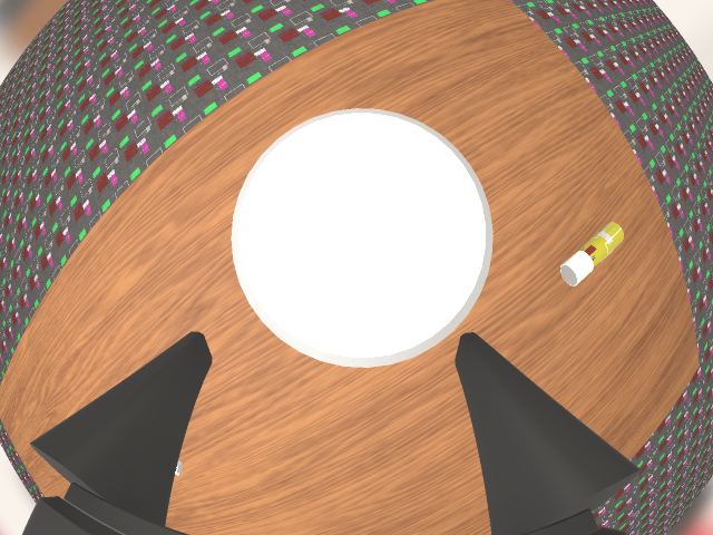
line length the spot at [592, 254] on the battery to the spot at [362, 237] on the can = 18.7 centimeters.
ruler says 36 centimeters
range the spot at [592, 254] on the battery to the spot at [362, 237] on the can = 36 centimeters.
